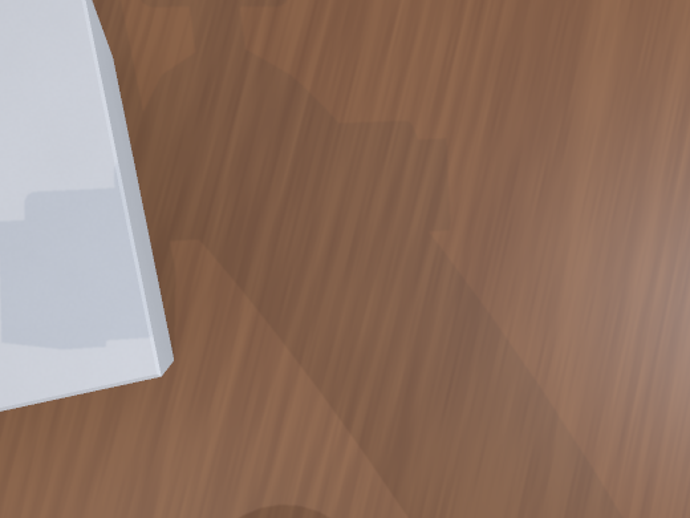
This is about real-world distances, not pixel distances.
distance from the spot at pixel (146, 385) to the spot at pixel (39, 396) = 70 millimeters
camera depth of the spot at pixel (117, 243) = 169 millimeters
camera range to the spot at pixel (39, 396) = 163 millimeters
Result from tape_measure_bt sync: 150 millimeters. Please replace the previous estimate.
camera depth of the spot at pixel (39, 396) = 150 millimeters
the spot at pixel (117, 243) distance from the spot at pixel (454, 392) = 116 millimeters
